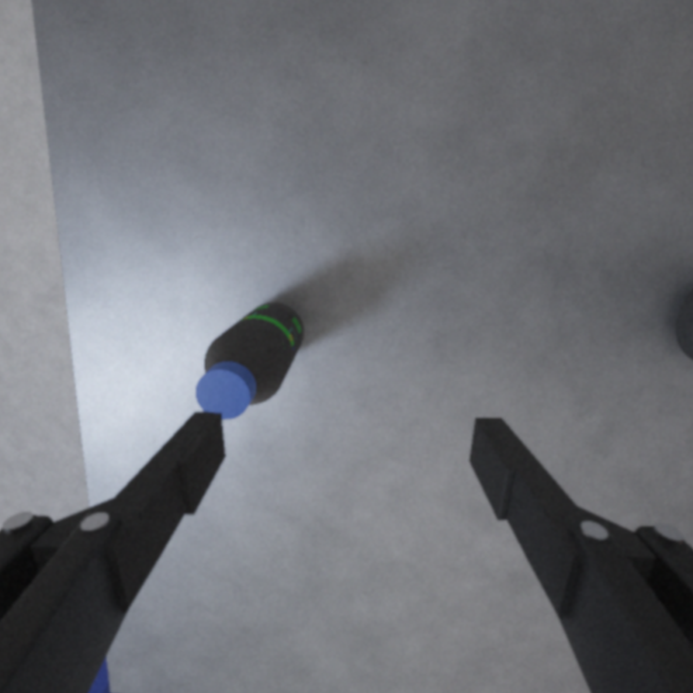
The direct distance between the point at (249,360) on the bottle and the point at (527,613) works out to 453 mm.
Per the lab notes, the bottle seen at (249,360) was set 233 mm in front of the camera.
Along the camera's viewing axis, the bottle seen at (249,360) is 233 mm out.
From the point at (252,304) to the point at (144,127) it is 162 mm.
